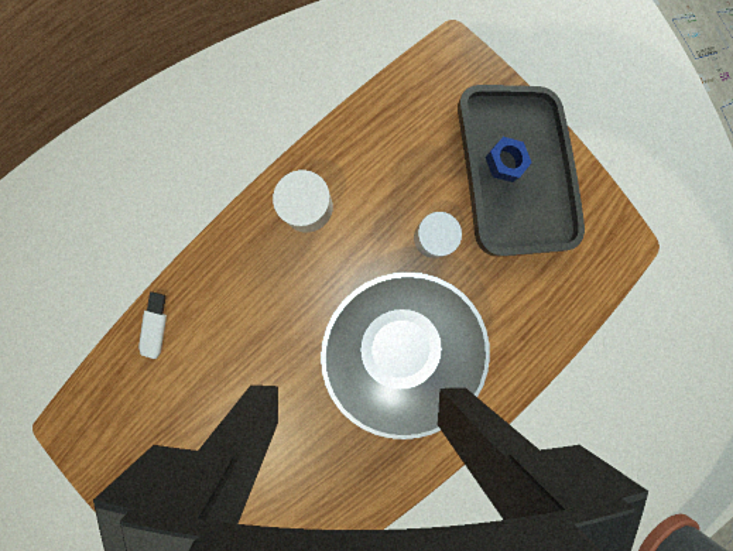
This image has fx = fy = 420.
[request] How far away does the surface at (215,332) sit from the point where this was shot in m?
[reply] Estimated at 0.336 m.
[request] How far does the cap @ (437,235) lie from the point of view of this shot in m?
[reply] The camera is 0.312 m from the cap @ (437,235).
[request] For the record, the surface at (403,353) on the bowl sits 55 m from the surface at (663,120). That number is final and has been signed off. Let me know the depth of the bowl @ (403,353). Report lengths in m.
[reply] About 0.334 m from the camera.
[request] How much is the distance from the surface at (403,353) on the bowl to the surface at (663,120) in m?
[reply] 55 m can't be right. It looks like about 0.364 m.
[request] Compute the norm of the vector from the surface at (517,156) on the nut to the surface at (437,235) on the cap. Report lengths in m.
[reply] 0.106 m
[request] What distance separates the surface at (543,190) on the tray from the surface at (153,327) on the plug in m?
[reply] ~0.356 m
